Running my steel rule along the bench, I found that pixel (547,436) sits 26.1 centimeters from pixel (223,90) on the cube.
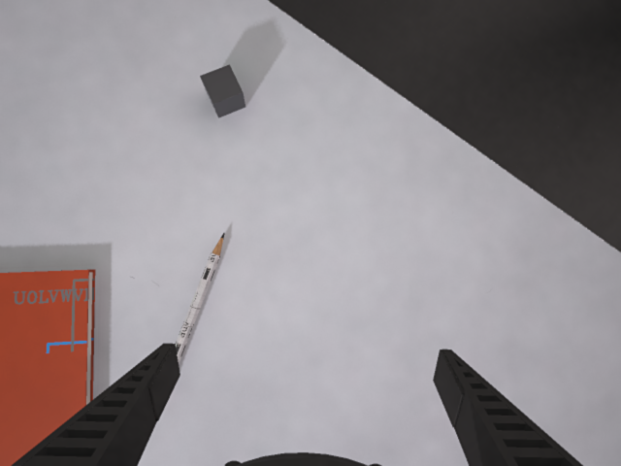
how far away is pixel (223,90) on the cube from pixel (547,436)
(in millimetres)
261 mm

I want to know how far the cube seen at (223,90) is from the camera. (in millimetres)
approx. 245 mm

